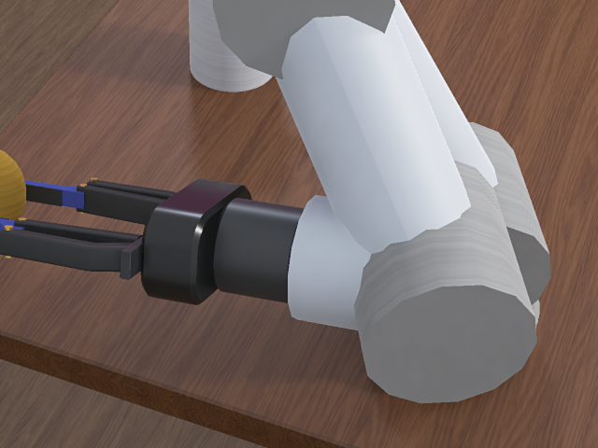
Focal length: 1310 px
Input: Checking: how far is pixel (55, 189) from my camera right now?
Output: Approx. 78.4 cm
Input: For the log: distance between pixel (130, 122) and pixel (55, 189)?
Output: Approx. 25.8 cm
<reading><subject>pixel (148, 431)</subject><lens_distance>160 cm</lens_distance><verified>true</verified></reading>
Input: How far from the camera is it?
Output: 160 cm
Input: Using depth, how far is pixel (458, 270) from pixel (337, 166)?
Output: Approx. 8.3 cm
